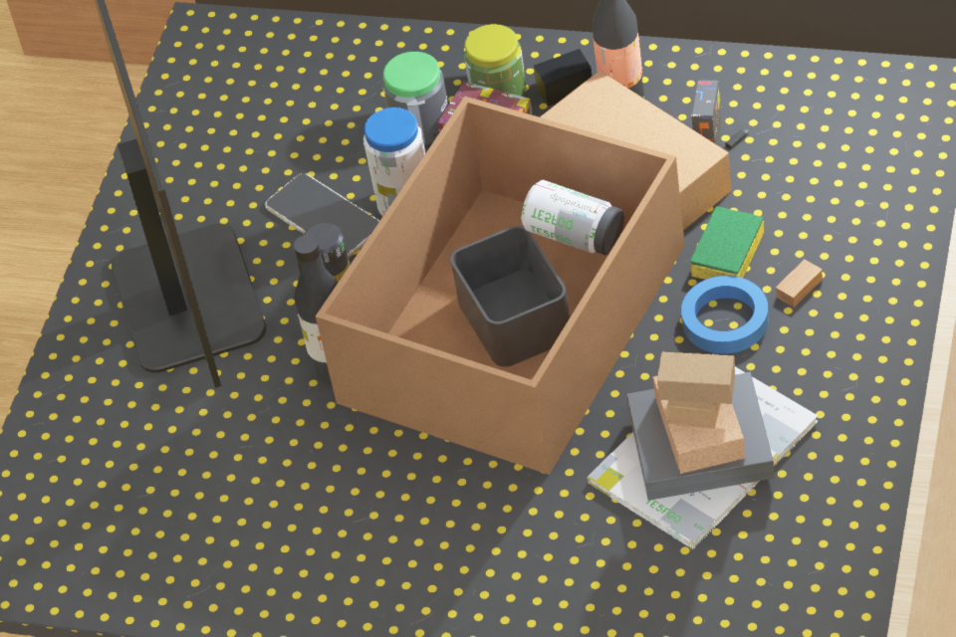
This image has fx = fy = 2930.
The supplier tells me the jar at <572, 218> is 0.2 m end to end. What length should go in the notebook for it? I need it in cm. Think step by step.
True size ≈ 20.0 cm (given)
Answer: 20.0 cm
